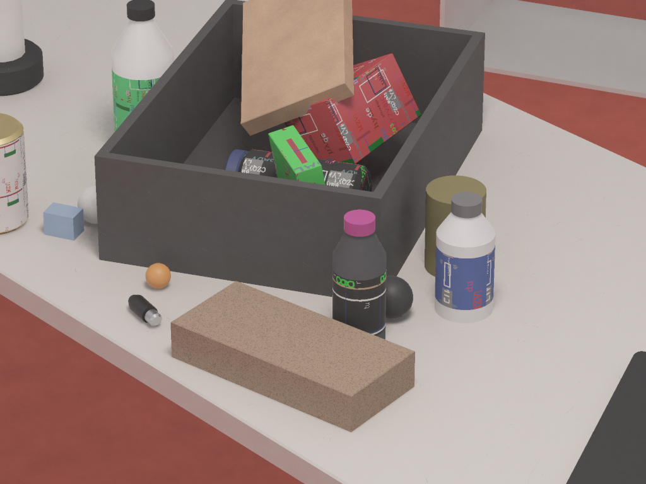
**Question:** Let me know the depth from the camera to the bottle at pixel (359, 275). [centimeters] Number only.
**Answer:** 264

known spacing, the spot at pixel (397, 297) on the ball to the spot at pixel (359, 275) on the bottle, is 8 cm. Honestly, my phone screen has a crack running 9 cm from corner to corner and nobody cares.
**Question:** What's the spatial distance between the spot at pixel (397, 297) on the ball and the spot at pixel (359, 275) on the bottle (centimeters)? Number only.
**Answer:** 8

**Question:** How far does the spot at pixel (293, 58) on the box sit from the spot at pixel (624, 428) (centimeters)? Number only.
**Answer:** 59

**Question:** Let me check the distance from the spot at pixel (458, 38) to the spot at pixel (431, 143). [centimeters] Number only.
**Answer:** 20

